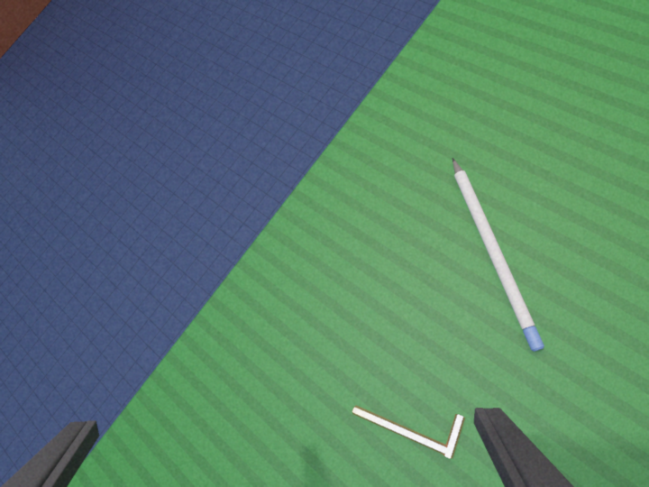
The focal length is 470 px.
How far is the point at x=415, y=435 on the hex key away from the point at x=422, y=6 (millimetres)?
1179mm
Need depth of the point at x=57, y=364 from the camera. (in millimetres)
1145mm
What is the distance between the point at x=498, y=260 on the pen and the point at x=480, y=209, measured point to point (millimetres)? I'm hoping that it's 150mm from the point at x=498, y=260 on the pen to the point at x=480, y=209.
34mm
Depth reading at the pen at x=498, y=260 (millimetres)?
276mm
